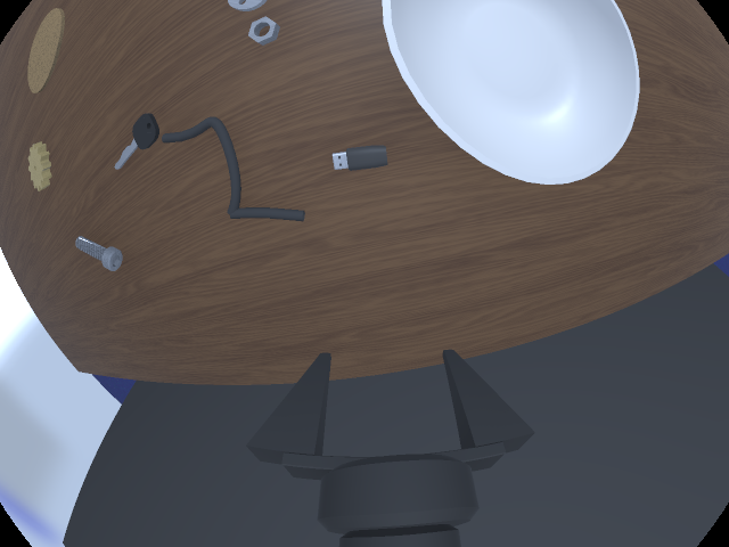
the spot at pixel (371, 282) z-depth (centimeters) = 16
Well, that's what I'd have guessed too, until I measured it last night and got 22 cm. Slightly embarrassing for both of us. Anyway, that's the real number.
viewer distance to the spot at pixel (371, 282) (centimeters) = 22
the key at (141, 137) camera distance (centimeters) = 15
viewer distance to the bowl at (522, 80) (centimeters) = 12
